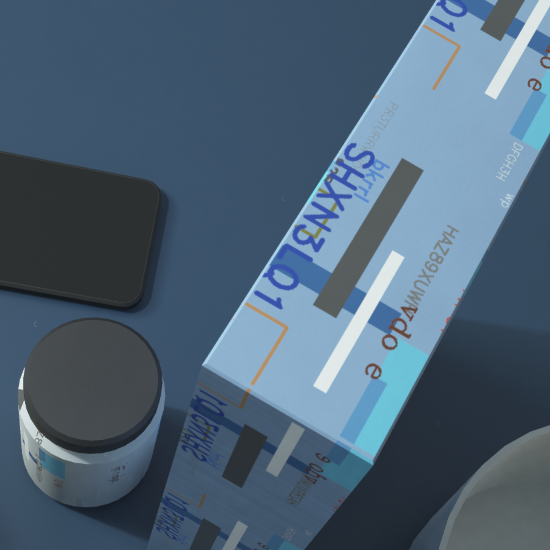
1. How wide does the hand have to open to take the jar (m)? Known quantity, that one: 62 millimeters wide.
0.062 m
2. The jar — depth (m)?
0.54 m
